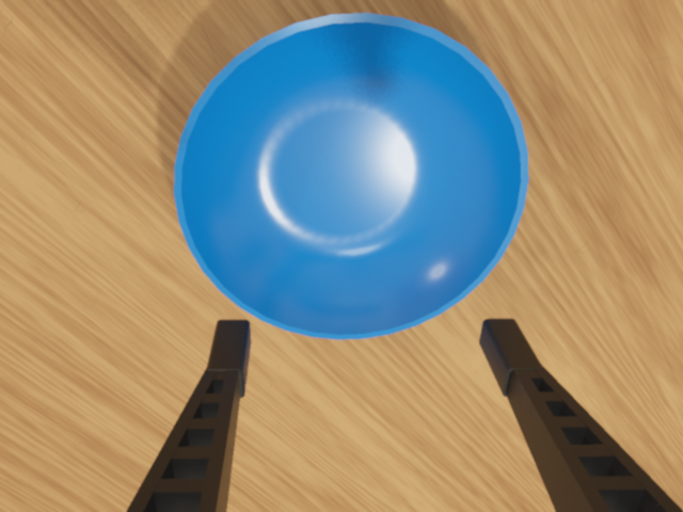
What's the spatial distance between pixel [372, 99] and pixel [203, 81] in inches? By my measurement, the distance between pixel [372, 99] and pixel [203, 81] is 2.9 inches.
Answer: 2.9 inches
